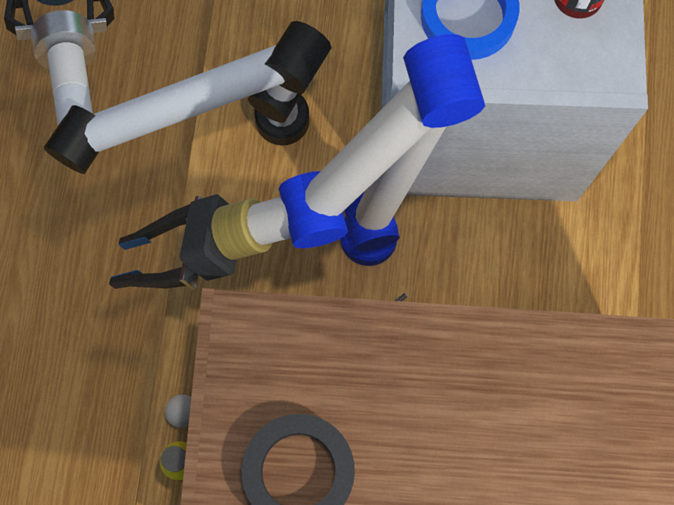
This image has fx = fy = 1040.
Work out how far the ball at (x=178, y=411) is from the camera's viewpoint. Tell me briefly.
Depth: 1.3 m.
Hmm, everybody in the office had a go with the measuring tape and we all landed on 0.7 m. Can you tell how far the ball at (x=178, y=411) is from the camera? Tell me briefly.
The camera is 0.7 m from the ball at (x=178, y=411).
